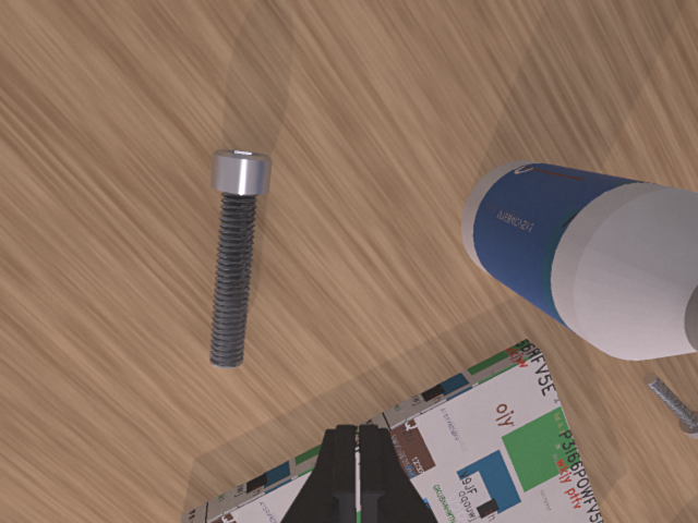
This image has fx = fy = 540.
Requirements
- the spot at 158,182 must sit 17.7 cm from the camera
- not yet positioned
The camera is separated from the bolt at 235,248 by 23.1 cm.
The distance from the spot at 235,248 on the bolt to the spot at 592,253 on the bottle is 14 cm.
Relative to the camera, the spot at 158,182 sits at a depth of 23.5 cm.
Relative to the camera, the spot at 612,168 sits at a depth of 27.4 cm.
